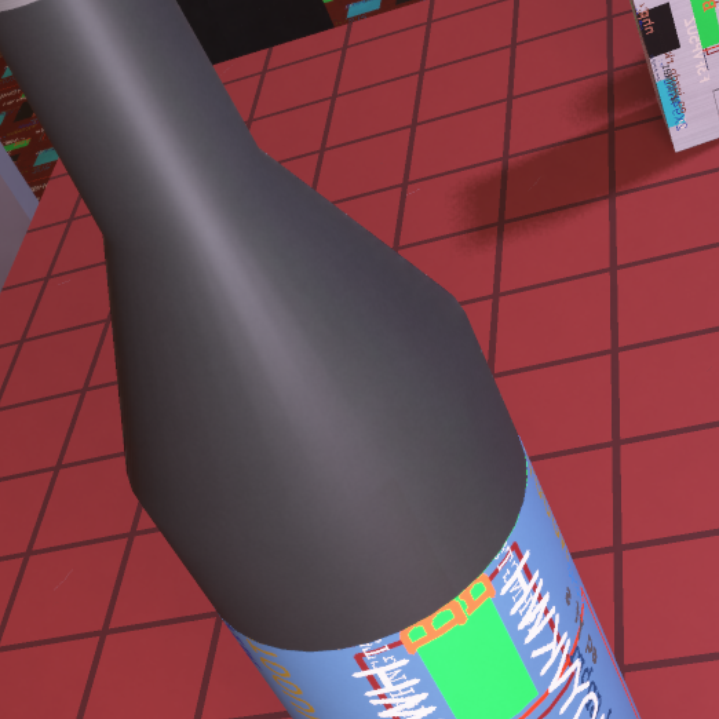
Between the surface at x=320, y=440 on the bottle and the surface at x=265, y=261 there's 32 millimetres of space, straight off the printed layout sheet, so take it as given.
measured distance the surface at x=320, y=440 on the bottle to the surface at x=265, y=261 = 32 millimetres.
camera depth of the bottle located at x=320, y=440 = 251 millimetres.
